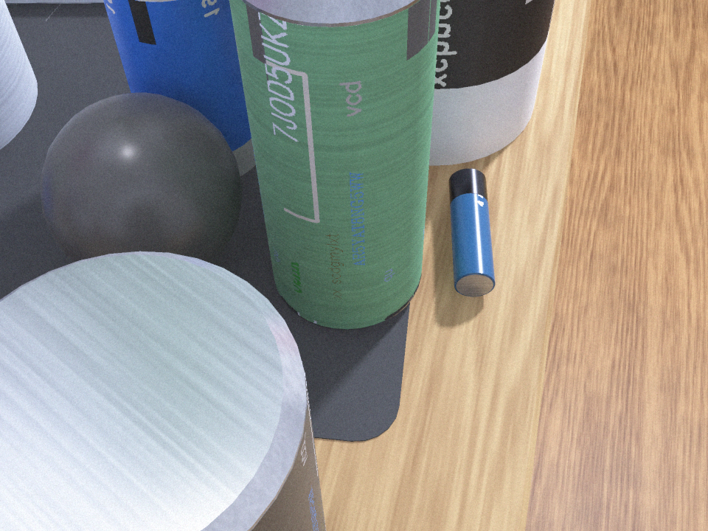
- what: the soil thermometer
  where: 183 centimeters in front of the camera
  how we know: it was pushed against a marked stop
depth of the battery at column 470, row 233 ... 30 centimeters
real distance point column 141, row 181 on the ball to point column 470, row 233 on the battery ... 12 centimeters
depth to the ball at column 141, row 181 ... 26 centimeters
